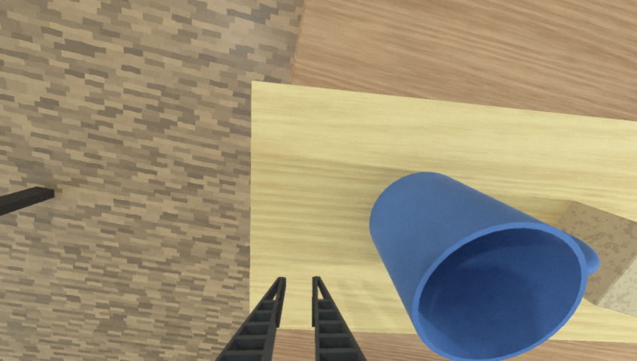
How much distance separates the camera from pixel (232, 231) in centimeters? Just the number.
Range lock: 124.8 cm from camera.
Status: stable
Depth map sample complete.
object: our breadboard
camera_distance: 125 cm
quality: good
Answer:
124.8
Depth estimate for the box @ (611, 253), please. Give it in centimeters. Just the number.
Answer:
19.6
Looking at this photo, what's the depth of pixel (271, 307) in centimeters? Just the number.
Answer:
13.8
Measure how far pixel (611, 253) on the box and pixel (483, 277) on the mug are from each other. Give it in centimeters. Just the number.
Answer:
11.2
